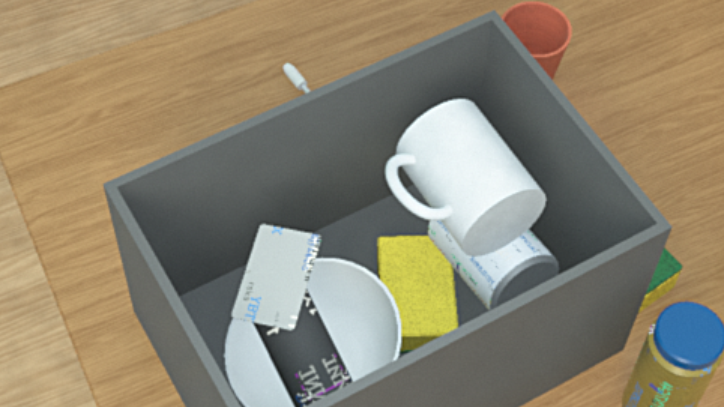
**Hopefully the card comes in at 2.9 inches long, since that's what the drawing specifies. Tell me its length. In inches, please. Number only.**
3.3

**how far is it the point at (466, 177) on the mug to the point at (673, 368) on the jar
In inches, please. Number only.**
9

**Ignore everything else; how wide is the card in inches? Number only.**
2.1

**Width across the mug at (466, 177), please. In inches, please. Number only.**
5.2

